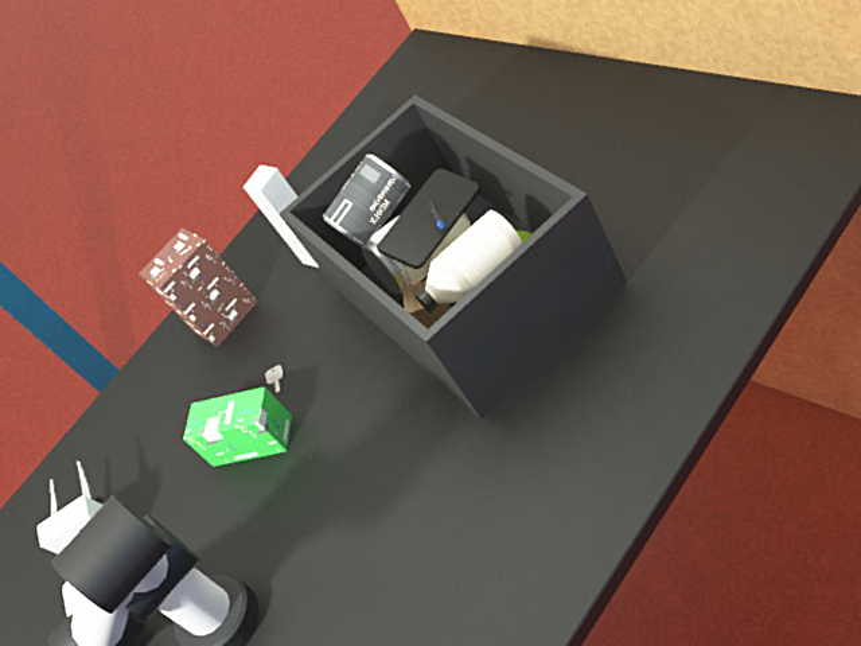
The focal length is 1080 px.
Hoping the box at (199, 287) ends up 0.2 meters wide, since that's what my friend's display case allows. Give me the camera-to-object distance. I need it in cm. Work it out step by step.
True span: about 10.0 cm
Edges: (175, 310), (224, 263)
Apparent span = sqrt((224 - 175)^2 + (310 - 263)^2) = 68 px
Distance from the camera = focal length * true span / apparent span = 1080 * 10.0 / 68 = 158.8 cm
